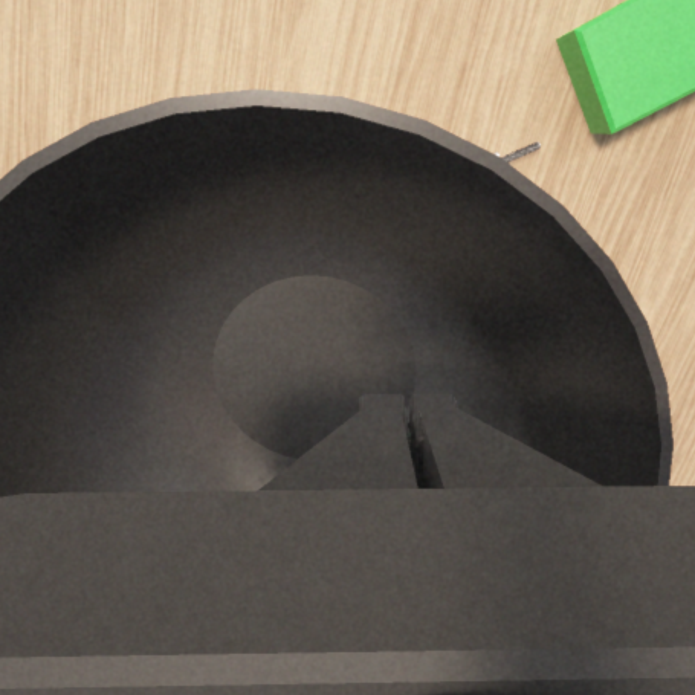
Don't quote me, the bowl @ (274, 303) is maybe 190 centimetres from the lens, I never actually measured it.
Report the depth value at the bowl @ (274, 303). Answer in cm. 20.8 centimetres, roughly.
